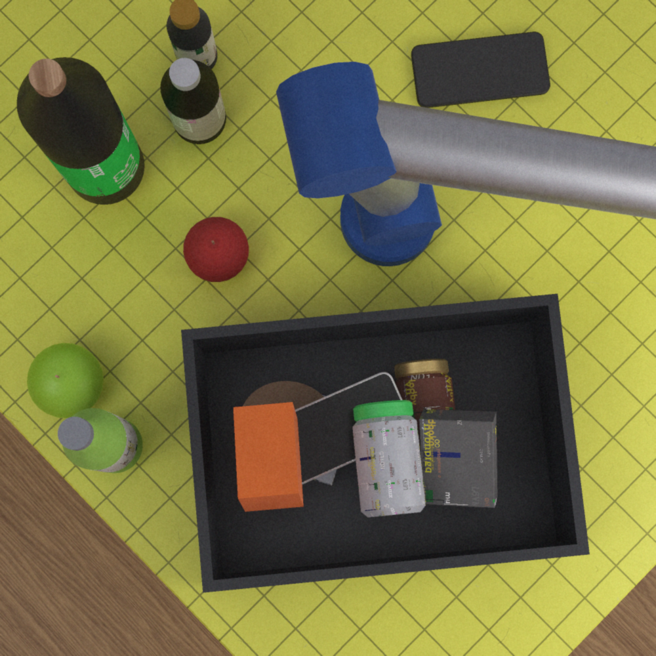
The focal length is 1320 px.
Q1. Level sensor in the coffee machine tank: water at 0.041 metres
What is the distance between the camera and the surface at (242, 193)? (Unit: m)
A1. 1.5 metres

